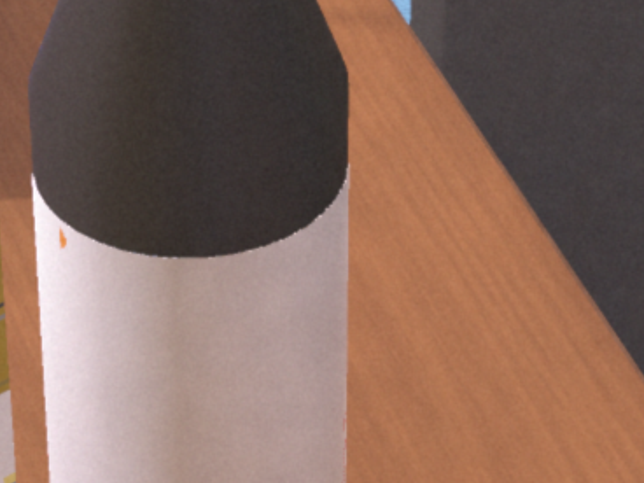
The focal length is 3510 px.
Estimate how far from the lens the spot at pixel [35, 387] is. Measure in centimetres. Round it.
Roughly 63 centimetres.

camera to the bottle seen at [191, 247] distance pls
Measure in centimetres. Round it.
Roughly 51 centimetres.

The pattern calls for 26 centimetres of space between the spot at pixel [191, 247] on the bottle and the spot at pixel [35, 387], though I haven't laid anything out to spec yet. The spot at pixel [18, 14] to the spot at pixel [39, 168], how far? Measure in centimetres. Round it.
Roughly 20 centimetres.

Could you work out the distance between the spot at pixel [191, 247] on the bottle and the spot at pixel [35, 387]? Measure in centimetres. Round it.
Roughly 12 centimetres.

